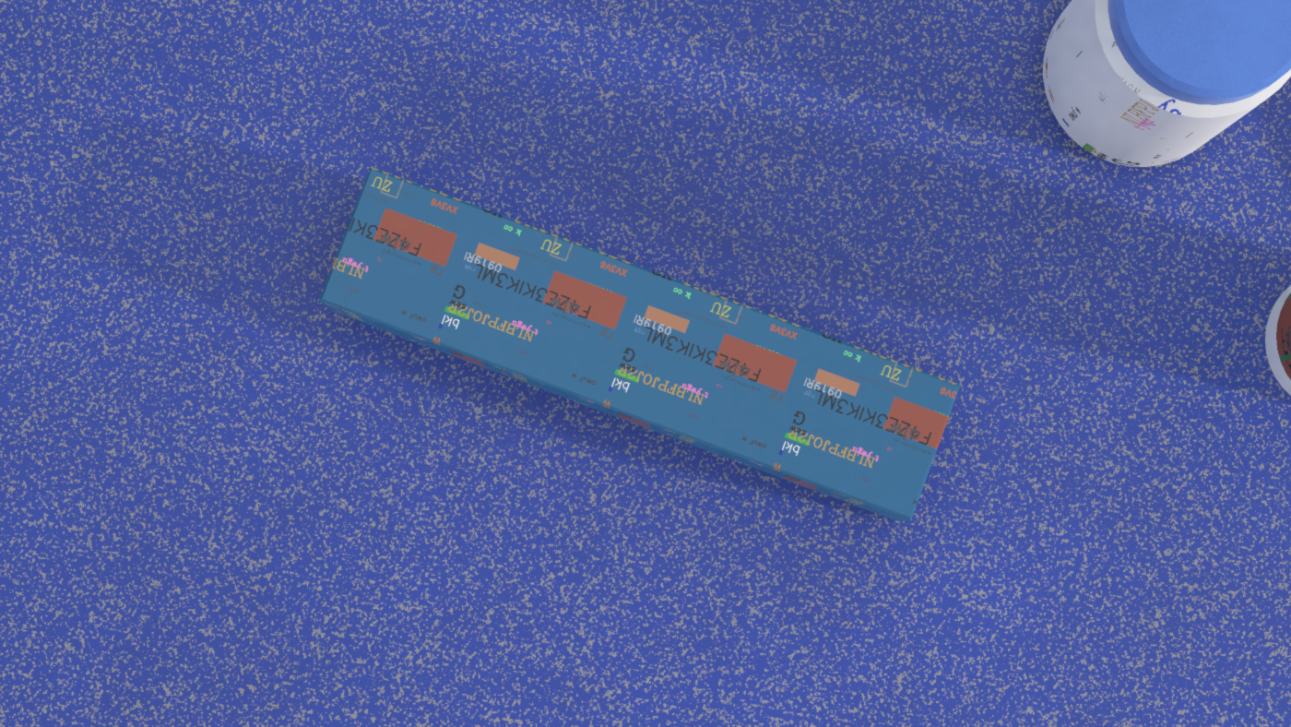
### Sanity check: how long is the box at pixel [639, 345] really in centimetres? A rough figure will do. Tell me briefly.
Around 19 centimeters, longest side.

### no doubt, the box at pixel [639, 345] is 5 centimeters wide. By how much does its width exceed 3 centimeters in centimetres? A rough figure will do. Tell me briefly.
That would be 2 centimeters.

